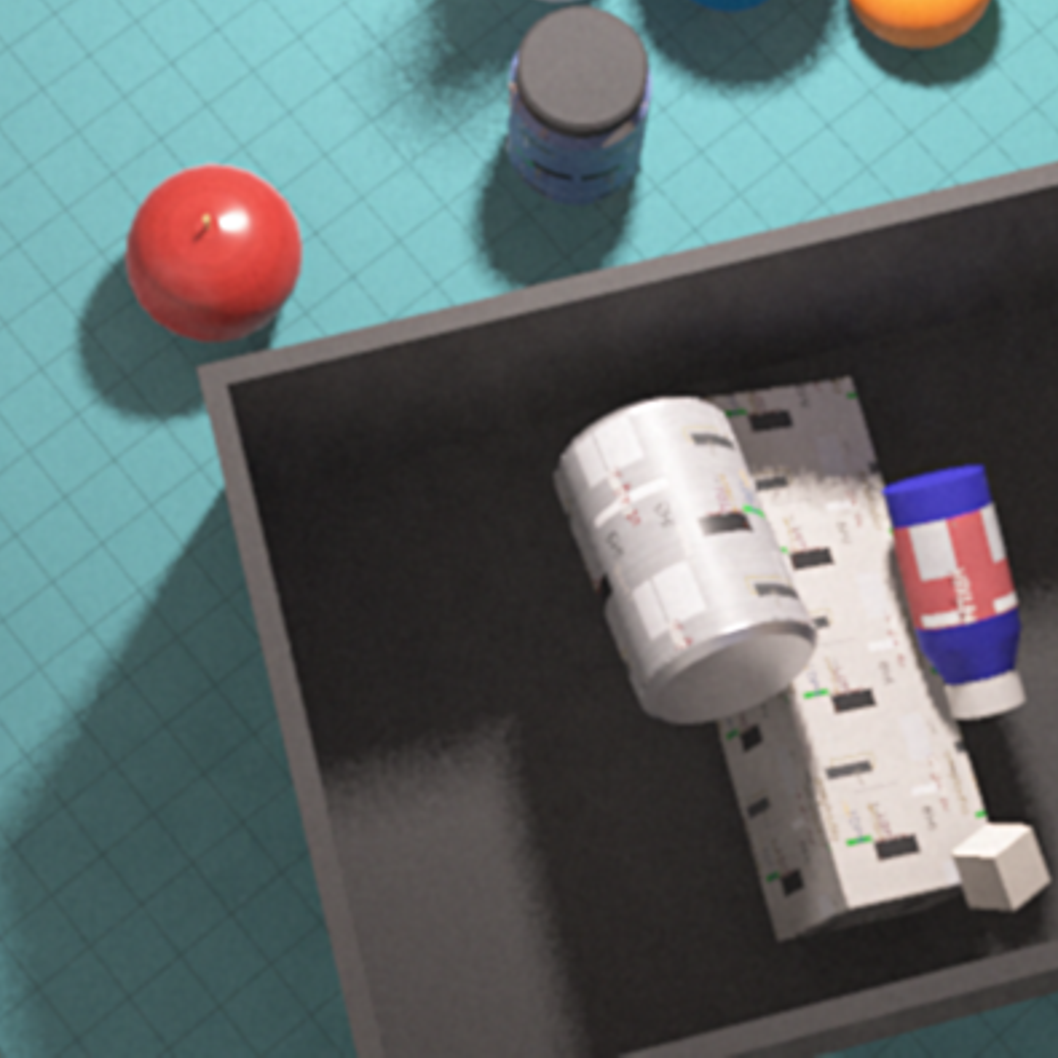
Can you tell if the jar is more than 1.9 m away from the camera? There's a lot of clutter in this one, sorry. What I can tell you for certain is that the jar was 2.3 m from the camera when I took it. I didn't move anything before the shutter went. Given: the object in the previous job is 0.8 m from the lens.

yes

